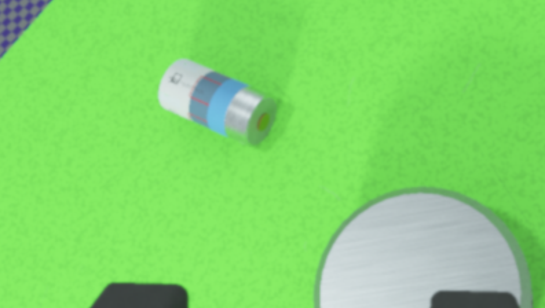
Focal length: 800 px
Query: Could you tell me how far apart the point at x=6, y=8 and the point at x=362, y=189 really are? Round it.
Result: 118 centimeters
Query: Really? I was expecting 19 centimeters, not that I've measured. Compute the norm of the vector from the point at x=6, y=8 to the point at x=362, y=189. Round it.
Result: 118 centimeters
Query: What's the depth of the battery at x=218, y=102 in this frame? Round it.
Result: 37 centimeters
